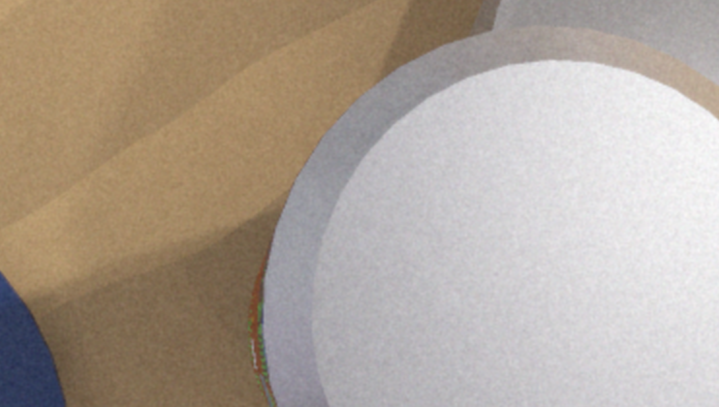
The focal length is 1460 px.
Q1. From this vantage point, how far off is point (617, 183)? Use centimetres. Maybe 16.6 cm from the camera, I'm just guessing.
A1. Around 13 cm

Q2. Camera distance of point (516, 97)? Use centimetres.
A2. Around 13 cm

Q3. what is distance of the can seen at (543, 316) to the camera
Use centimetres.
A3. Around 12.8 cm

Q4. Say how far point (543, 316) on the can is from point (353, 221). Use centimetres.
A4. Around 1.9 cm

